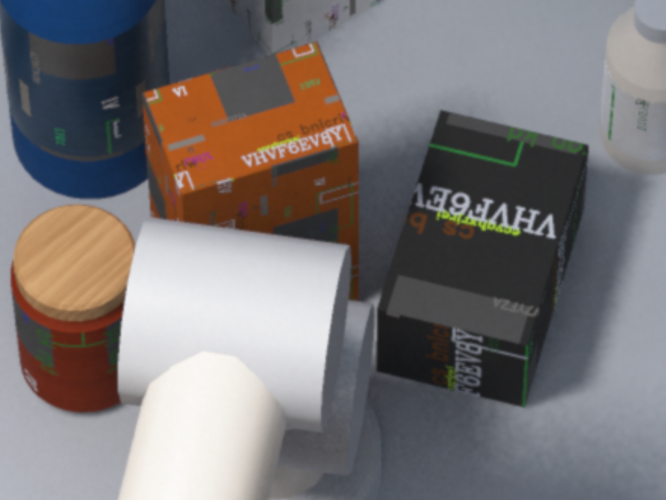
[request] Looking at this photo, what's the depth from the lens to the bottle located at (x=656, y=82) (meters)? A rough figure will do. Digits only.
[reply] 2.6
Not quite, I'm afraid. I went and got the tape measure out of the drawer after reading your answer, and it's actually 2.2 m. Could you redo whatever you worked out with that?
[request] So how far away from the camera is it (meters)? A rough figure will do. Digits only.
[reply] 2.2
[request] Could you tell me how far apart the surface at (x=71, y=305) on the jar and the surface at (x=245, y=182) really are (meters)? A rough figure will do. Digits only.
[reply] 0.1
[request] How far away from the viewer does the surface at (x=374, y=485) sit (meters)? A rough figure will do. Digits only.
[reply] 2.2
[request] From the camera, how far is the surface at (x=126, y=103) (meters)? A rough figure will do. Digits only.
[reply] 2.2
